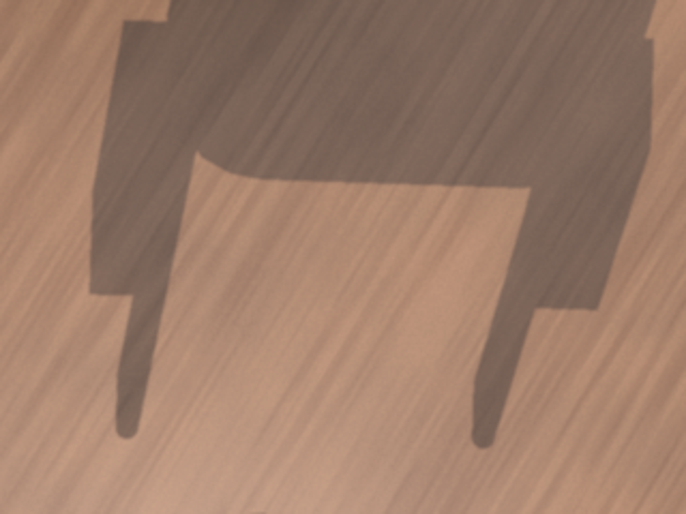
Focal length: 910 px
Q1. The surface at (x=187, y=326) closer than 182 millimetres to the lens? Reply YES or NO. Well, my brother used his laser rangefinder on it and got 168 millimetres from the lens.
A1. YES

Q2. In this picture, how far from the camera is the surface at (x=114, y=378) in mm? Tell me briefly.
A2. The depth is 167 millimetres.

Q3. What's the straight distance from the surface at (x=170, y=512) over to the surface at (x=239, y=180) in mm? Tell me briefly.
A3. It comes to 63 millimetres.

